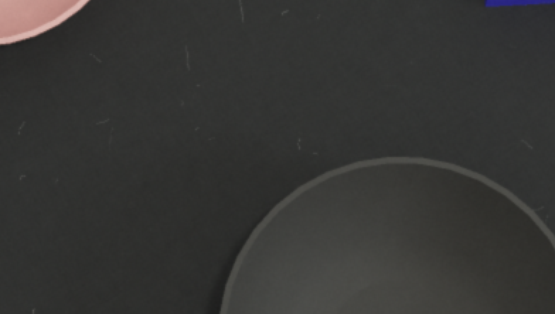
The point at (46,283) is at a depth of 119 cm.
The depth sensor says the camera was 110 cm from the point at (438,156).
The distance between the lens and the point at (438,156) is 110 cm.
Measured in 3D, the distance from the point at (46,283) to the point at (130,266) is 4 cm.
